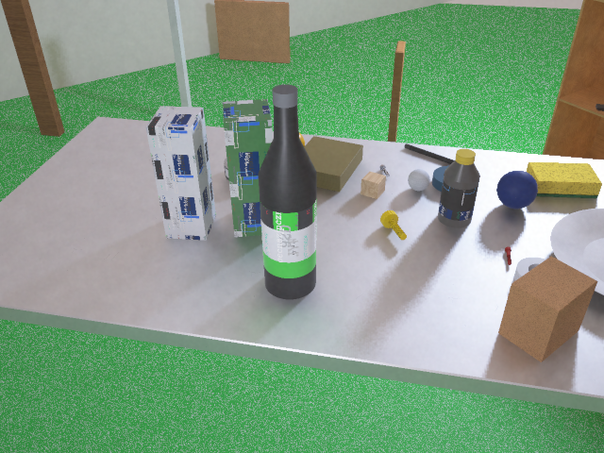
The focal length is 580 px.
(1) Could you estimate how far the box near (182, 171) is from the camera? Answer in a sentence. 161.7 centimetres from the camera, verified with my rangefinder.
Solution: The camera sees the box near (182, 171) at a depth of 161.7 centimetres.
